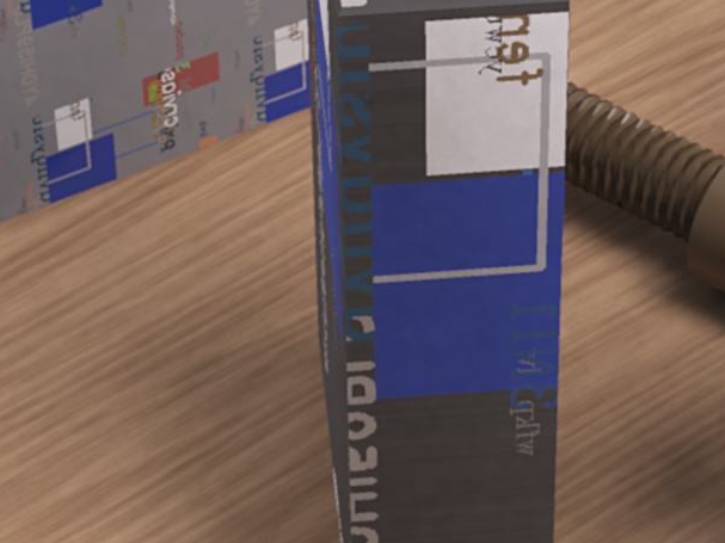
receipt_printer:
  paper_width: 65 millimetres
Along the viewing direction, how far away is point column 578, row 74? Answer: Approximately 805 millimetres
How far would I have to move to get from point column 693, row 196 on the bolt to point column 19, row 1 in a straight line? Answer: Approximately 144 millimetres
